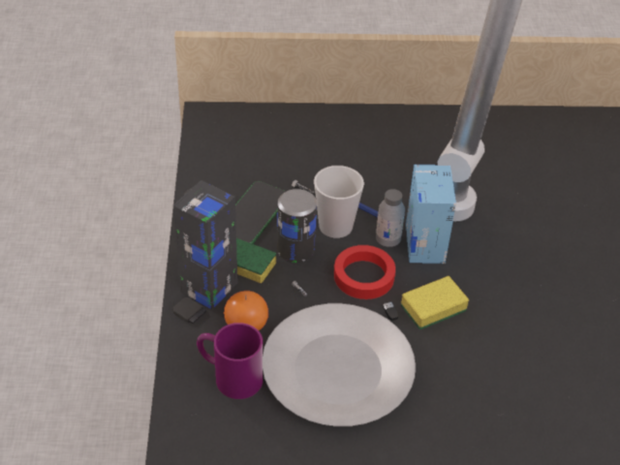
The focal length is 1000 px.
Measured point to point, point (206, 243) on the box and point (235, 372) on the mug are 0.2 meters apart.
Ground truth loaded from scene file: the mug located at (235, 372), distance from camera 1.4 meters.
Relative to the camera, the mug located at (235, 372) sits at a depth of 1.4 meters.
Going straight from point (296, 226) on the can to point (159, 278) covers 1.2 meters.
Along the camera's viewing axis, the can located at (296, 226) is 1.6 meters out.
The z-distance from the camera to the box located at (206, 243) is 1.5 meters.
